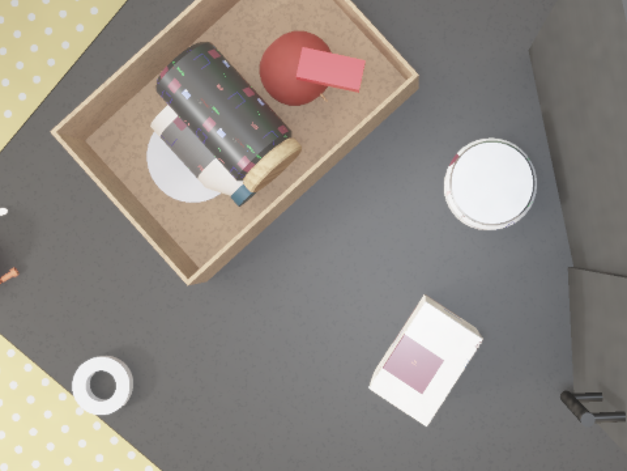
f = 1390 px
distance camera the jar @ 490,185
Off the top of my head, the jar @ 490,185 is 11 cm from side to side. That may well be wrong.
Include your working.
Actual size: about 8.8 cm
Edge pixels: (444, 184), (536, 184)
Size in pixels = 536 - 444 = 92 px
Distance = focal length * actual size / size in pixels = 1390 * 8.8 / 92 = 133.0 cm
